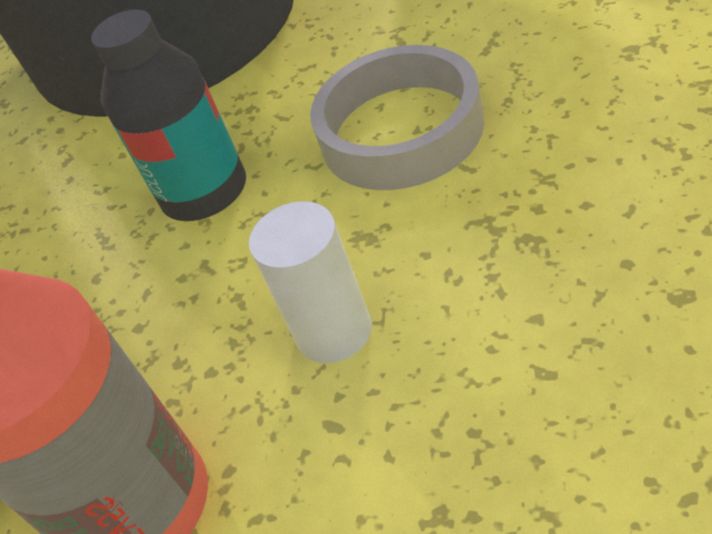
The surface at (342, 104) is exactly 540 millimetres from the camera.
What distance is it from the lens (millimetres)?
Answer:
540
